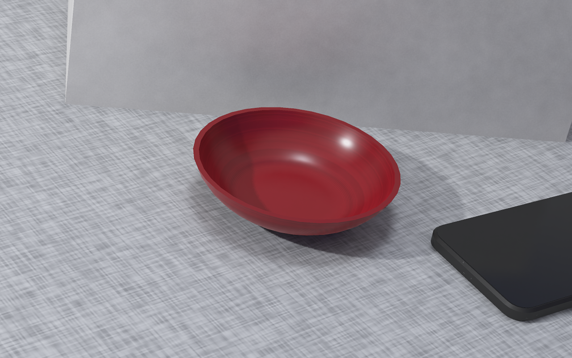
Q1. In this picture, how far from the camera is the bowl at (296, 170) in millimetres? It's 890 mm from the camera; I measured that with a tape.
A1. 890 mm

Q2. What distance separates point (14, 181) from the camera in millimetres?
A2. About 838 mm

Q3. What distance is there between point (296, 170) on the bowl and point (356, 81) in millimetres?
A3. About 87 mm

